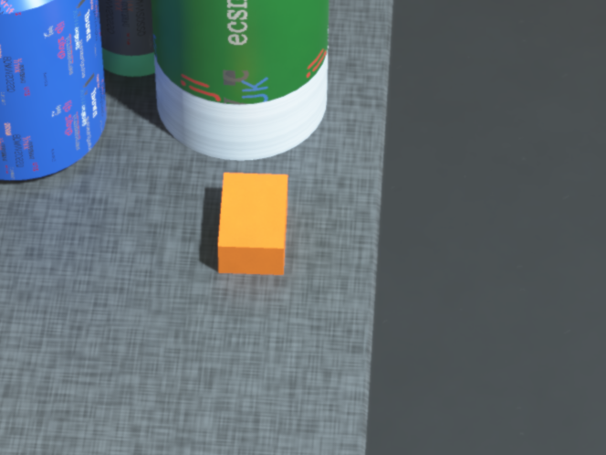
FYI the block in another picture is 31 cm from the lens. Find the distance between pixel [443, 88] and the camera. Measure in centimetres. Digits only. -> 217
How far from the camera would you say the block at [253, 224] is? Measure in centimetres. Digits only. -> 114
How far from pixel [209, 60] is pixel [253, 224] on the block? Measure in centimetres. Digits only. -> 8
